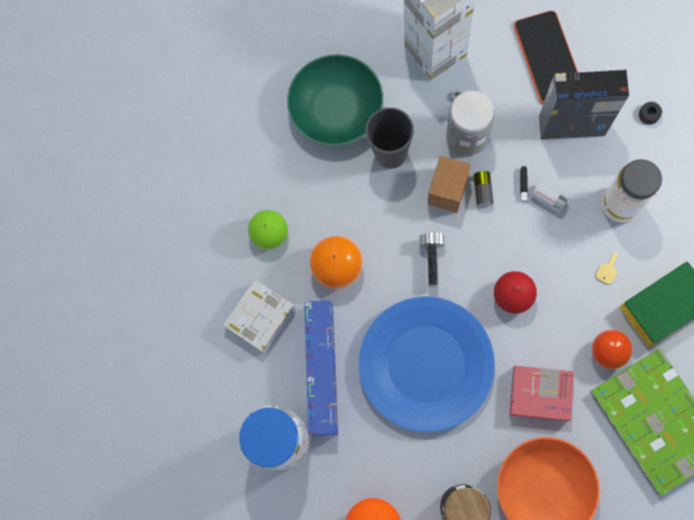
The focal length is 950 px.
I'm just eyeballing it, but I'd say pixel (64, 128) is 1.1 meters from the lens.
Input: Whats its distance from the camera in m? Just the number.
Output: 1.52
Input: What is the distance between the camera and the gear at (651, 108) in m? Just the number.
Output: 1.46
